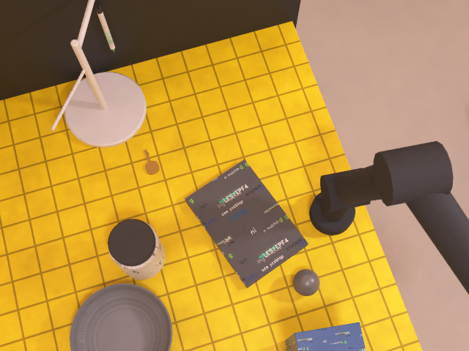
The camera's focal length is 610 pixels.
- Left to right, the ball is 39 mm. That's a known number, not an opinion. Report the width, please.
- 39 mm
